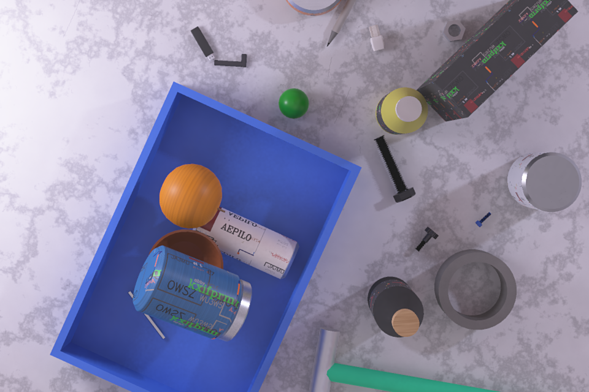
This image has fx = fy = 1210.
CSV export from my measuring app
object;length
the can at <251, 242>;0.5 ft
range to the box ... 5.8 ft
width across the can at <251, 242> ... 0.2 ft
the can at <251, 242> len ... 0.5 ft
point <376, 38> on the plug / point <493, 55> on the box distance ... 1 ft
